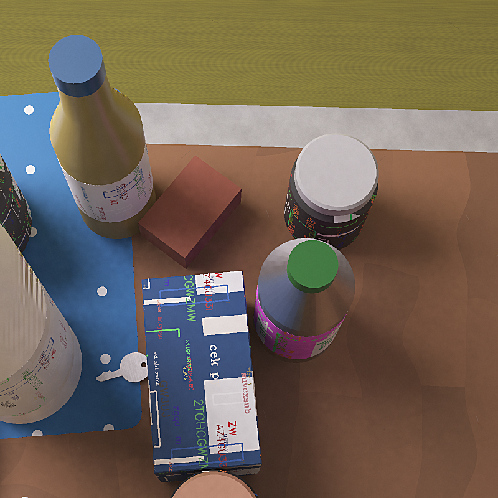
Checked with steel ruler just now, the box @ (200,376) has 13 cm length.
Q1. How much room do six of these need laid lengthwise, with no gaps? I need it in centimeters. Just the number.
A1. 78

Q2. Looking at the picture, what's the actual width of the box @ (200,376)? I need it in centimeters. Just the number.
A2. 6.9

